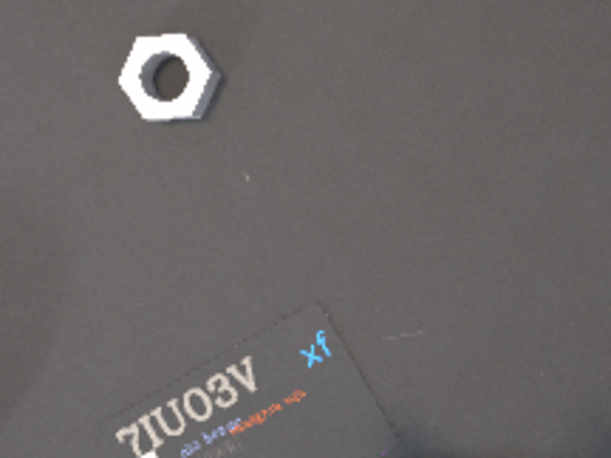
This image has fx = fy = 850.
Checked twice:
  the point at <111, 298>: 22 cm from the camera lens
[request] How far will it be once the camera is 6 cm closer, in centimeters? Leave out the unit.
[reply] 16
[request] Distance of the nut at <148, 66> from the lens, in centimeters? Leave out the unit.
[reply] 20.7
